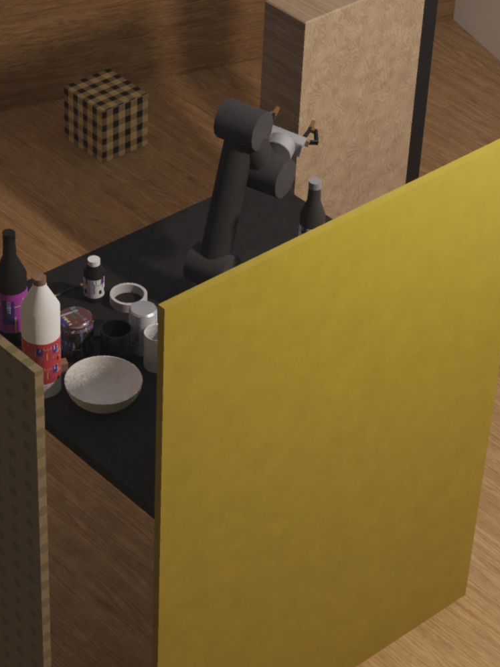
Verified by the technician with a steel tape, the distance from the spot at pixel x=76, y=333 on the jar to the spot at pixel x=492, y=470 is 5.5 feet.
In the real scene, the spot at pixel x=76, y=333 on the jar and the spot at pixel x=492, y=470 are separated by 5.5 feet, point to point.
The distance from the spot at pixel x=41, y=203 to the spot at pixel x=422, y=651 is 7.7 feet.
